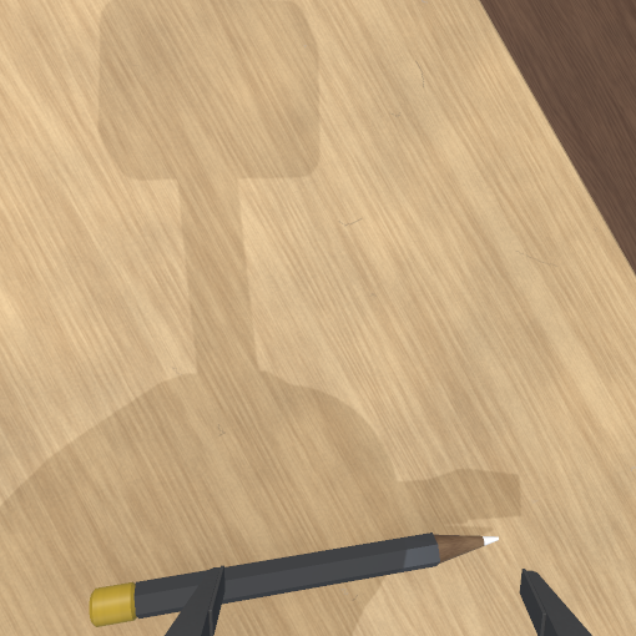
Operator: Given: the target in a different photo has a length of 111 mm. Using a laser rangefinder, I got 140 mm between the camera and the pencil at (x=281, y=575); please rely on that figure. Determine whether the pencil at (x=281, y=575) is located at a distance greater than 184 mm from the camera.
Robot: No.
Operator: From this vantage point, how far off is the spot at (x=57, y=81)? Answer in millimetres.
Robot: About 155 mm.
